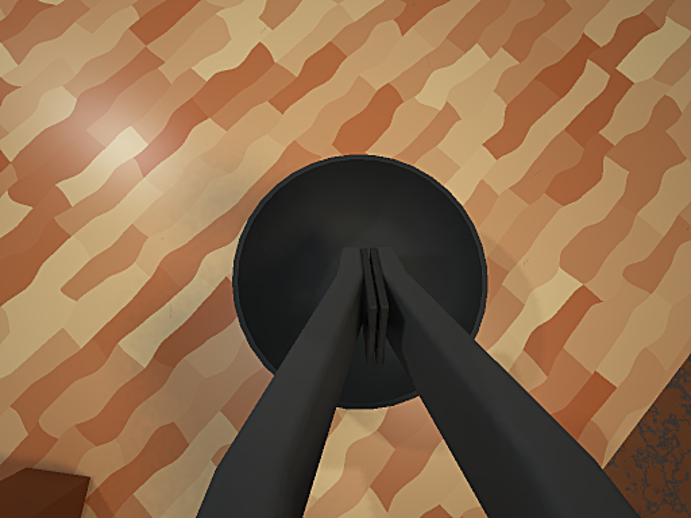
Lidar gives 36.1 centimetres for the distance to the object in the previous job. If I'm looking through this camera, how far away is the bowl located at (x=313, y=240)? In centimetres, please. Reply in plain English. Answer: The camera is separated from the bowl located at (x=313, y=240) by 20.7 centimetres.
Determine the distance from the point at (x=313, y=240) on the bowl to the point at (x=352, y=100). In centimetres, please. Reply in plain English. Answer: The segment joining the point at (x=313, y=240) on the bowl and the point at (x=352, y=100) has a length of 11.1 centimetres.
